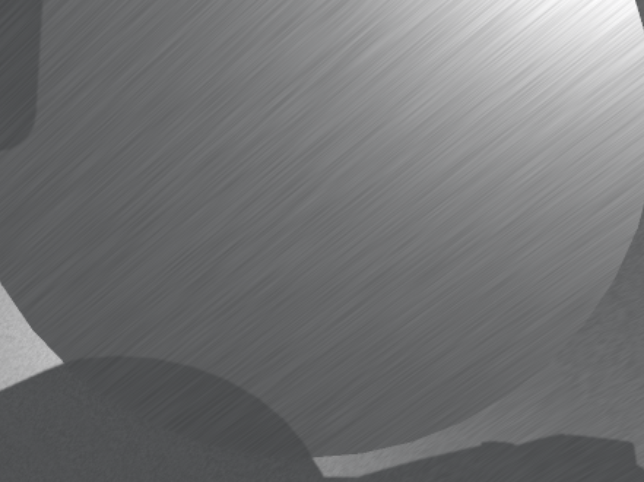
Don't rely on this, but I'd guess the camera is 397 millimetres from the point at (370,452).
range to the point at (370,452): 141 millimetres
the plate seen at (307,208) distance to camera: 122 millimetres
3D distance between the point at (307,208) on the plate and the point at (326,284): 14 millimetres
